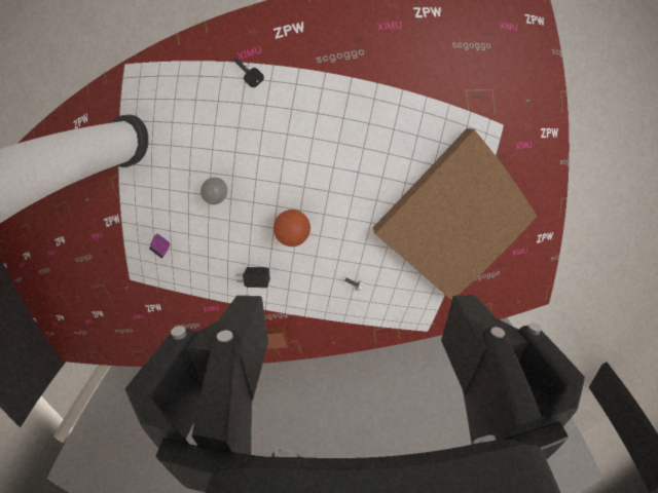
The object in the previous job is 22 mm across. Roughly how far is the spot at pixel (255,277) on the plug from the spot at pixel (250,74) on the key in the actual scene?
Going straight from the spot at pixel (255,277) on the plug to the spot at pixel (250,74) on the key covers 320 mm.

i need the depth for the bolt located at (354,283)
The distance from the camera to the bolt located at (354,283) is 499 mm.

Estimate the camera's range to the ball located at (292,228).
The z-distance from the camera to the ball located at (292,228) is 410 mm.

